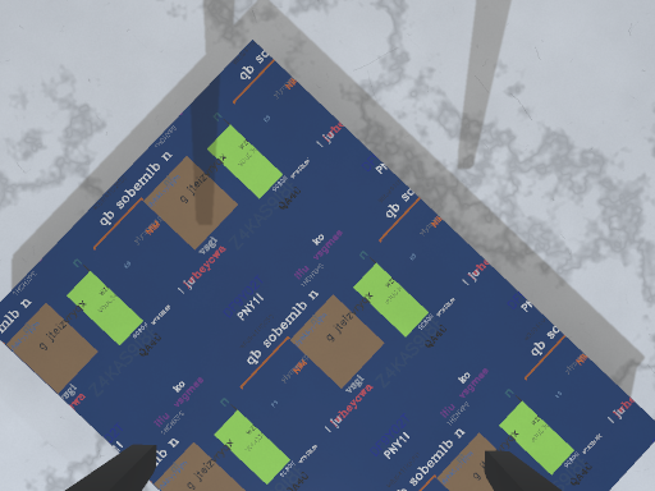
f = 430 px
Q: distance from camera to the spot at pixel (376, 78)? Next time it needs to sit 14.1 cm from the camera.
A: 19.5 cm
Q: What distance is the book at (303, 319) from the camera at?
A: 17.6 cm
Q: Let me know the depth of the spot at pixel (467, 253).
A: 17.7 cm
